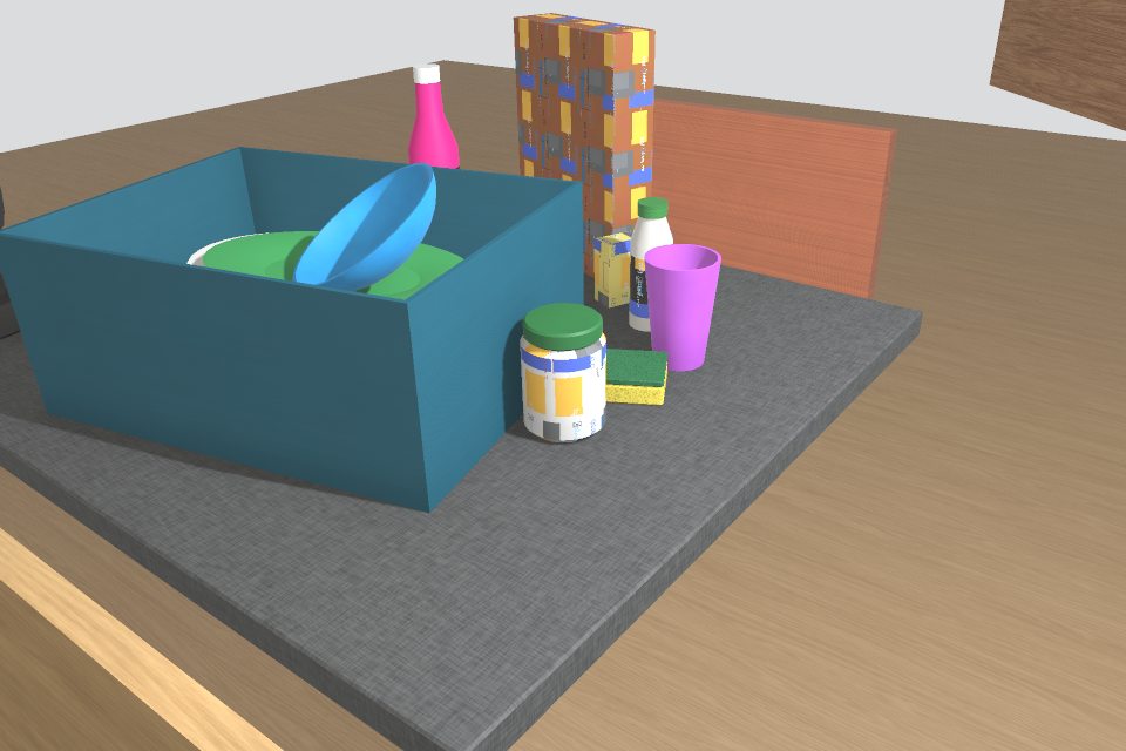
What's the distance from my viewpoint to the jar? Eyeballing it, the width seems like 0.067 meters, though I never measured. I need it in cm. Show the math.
Actual span ≈ 6.8 cm
Opposite edges: (522, 372), (605, 372)
Span in the image = 605 − 522 = 83 px
Focal length ≈ 930 px
Depth = focal length × actual span ÷ span in the image = 930 × 6.8 ÷ 83 = 76.2 cm
